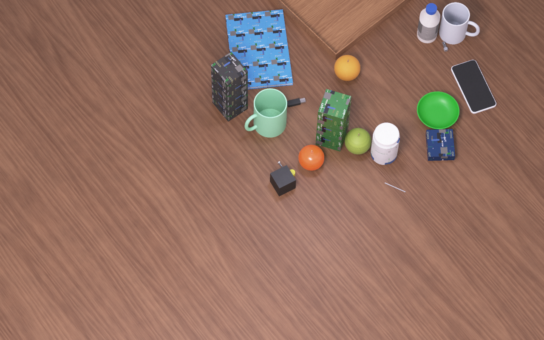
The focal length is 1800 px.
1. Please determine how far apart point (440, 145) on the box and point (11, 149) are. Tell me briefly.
I'd say 1.16 meters.
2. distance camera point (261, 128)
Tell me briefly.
Its depth is about 4.87 meters.
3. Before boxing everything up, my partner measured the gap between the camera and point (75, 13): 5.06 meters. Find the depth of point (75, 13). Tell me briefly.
That's 5.06 meters.
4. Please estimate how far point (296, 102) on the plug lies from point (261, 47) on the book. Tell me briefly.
Straight line: 0.2 meters.
